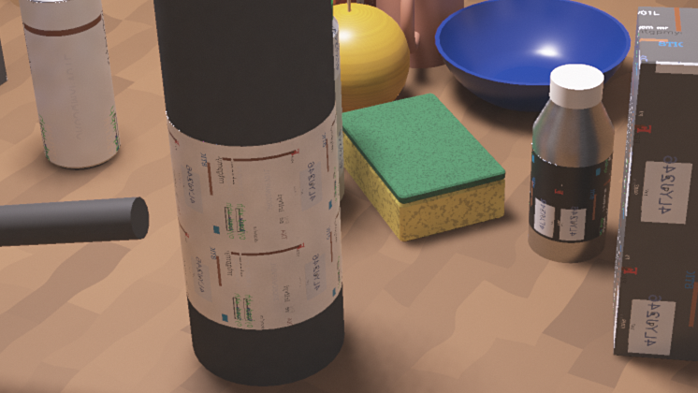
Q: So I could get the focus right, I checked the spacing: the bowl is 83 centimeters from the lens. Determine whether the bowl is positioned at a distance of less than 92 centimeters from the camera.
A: Yes
